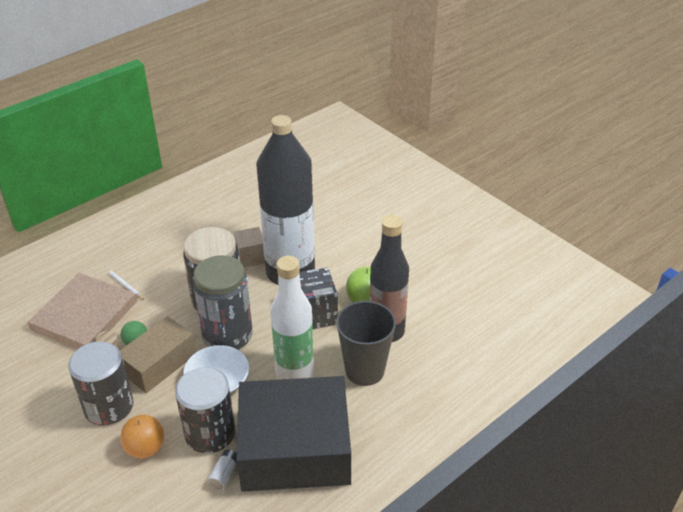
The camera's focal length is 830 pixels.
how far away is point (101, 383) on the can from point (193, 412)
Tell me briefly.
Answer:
Somewhere around 144 millimetres.
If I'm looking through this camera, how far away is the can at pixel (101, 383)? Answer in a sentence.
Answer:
It's 1162 millimetres away.
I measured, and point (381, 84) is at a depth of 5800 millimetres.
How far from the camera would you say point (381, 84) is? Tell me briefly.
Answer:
5800 millimetres.
